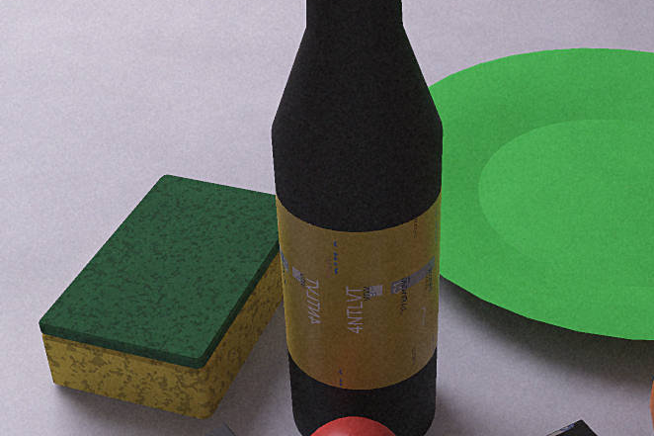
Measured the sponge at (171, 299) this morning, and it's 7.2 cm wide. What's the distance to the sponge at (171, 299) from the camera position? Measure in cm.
43.1 cm
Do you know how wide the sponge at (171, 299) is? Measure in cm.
7.2 cm
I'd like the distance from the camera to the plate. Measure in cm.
53.9 cm
